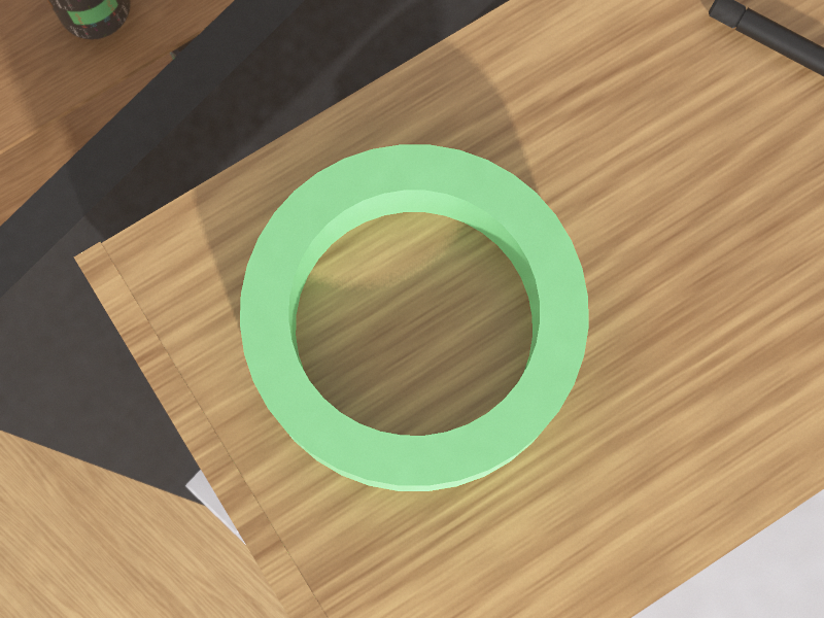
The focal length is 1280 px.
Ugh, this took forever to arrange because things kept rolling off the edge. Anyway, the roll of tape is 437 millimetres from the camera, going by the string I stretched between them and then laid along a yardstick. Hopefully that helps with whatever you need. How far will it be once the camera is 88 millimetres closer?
349 millimetres
